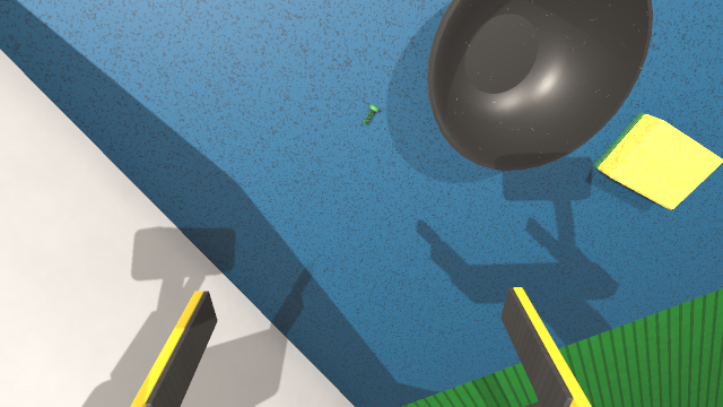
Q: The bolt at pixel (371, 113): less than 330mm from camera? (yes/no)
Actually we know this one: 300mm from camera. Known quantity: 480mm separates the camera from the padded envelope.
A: yes
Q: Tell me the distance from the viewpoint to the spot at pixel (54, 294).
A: approx. 217mm
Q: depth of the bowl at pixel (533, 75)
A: approx. 297mm
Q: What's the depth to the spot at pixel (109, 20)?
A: approx. 253mm
